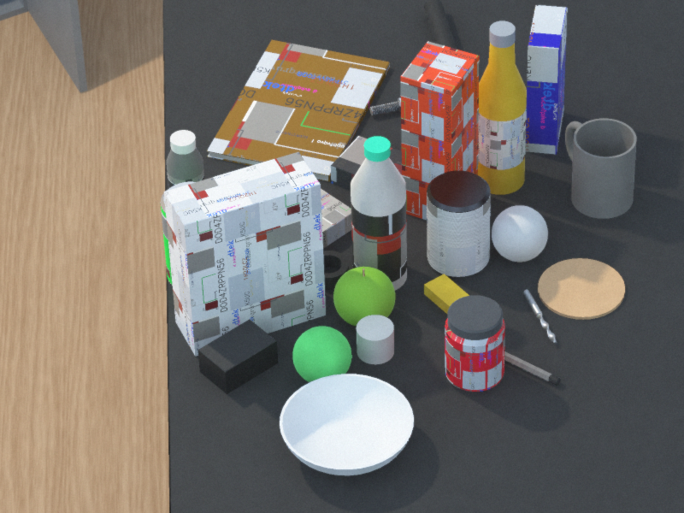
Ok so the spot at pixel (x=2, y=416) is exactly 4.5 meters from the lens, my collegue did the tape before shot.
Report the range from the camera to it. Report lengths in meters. 4.5 meters.
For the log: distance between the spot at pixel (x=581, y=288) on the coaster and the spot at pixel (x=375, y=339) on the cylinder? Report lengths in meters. 0.3 meters.
